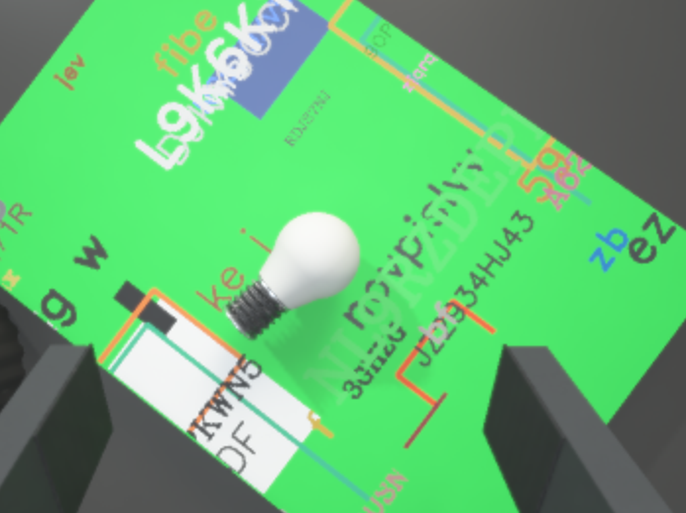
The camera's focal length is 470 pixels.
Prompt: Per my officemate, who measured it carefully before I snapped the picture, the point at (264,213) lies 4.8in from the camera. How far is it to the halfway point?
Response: 2.4in.

